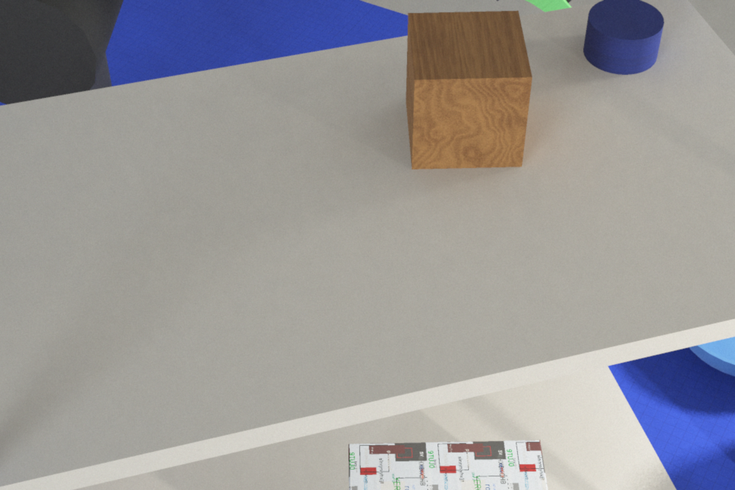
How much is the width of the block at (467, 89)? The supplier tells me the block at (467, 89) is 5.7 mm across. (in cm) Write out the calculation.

5.7 mm can't be right, so I'll go by the picture.
Depth ≈ 55.8 cm
Edge pixels: (406, 91), (530, 88)
Size in the image = √((530 - 406)² + (91 - 88)²) = 124 px
Focal length ≈ 1220 px
Real size = depth · size in the image / focal length = 55.8 · 124 / 1220 = 5.7 cm
